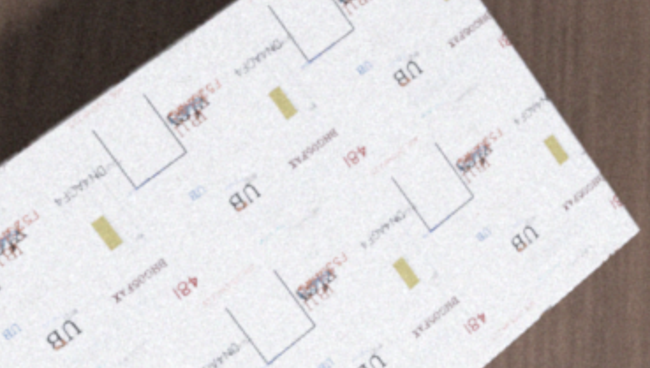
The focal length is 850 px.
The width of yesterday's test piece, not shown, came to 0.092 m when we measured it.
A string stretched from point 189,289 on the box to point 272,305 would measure 0.022 m.
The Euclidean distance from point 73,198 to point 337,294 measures 0.074 m.
